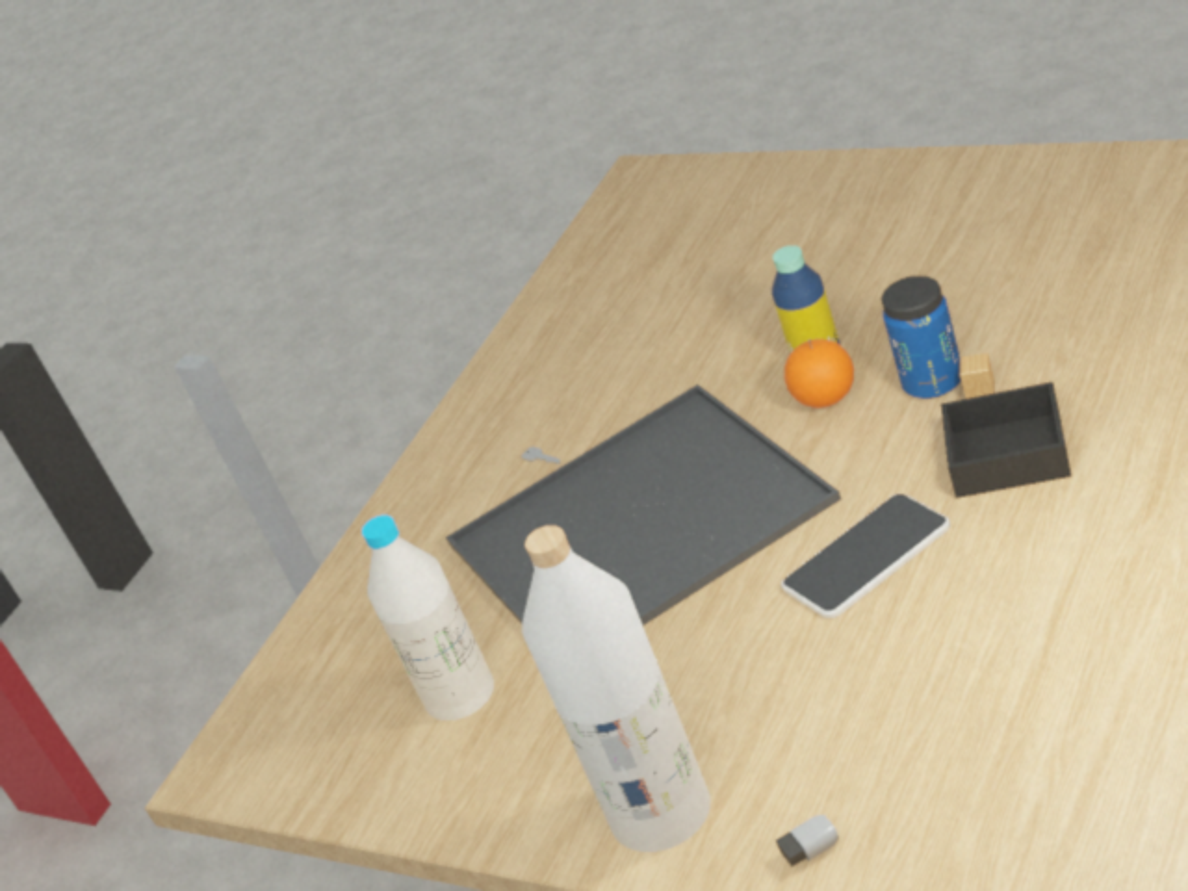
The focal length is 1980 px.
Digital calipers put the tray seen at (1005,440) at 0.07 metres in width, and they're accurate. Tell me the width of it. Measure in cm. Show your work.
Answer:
Real span ≈ 7.0 cm (as stated)
So the width is 7.0 cm.
